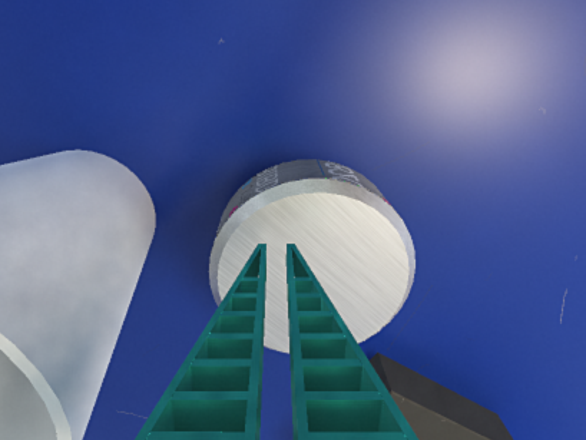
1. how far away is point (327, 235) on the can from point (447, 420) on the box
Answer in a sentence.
Going straight from point (447, 420) on the box to point (327, 235) on the can covers 0.134 meters.
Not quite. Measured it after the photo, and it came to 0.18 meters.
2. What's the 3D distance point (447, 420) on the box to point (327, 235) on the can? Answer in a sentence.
Taking depth into account, point (447, 420) on the box and point (327, 235) on the can are 0.18 meters apart.
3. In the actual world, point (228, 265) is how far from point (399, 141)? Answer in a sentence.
The straight-line distance between point (228, 265) and point (399, 141) is 0.122 meters.
